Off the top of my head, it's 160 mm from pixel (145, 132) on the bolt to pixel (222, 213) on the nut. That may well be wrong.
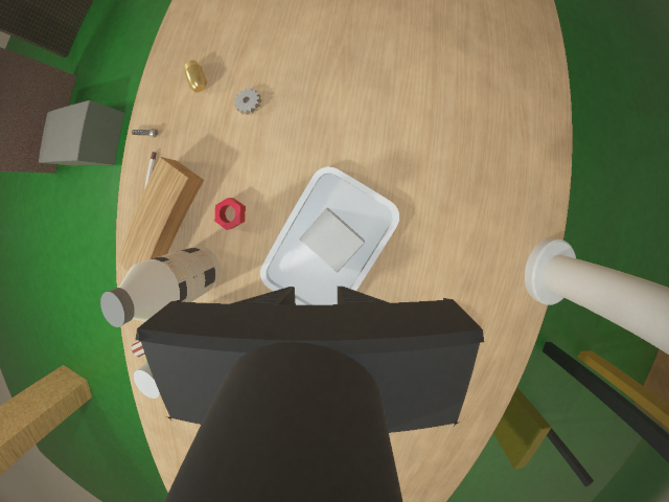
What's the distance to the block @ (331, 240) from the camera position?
277 mm
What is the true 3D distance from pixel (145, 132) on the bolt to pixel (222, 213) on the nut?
170 mm
